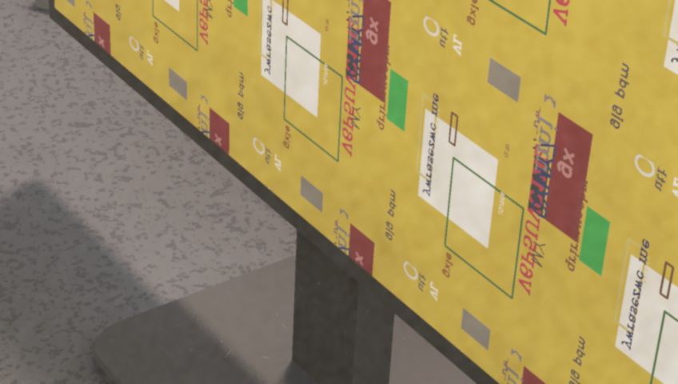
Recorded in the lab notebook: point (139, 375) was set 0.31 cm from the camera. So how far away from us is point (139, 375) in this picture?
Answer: About 90.5 cm, going by the photo. Is 0.31 cm a typo?
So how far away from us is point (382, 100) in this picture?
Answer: About 75.3 cm
